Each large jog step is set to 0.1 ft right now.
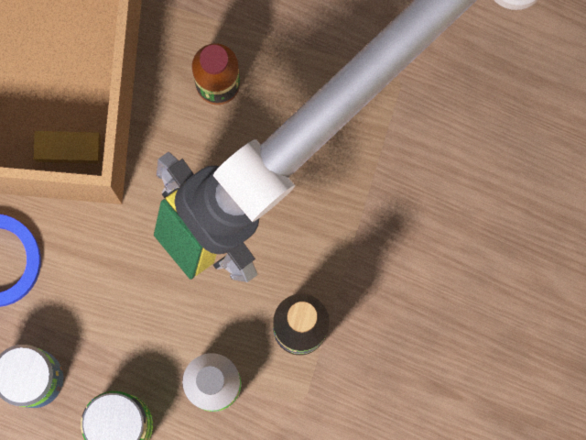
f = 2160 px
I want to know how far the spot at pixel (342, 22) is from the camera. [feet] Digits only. 8.1
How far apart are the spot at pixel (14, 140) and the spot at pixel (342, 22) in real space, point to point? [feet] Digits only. 1.3
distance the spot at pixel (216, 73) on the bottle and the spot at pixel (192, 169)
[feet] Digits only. 0.6
